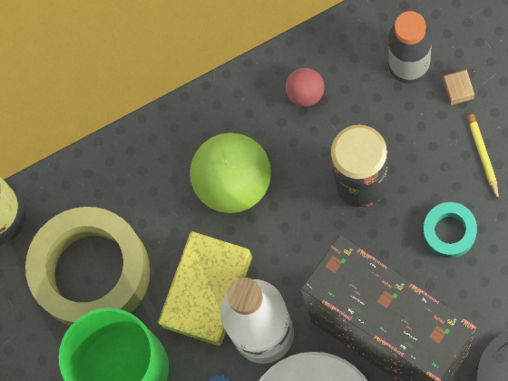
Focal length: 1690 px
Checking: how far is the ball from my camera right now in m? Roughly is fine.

1.7 meters

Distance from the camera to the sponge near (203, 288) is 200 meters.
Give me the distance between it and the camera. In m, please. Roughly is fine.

That 200 meters doesn't fit this picture. I'd estimate 1.7 meters.

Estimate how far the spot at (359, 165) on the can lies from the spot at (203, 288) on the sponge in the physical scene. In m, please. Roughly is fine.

0.2 meters

